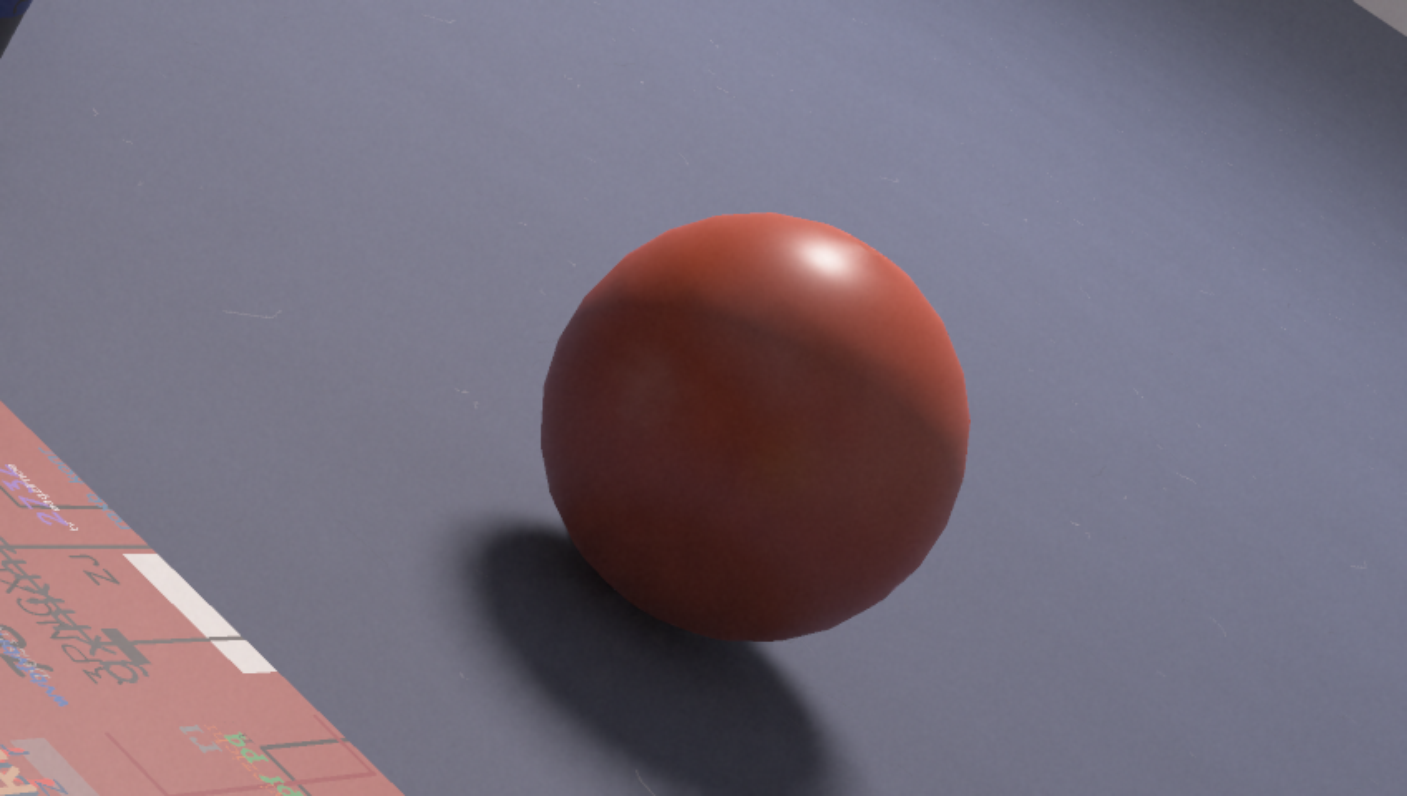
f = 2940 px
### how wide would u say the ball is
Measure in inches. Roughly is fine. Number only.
2

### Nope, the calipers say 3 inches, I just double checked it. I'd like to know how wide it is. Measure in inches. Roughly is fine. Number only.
3

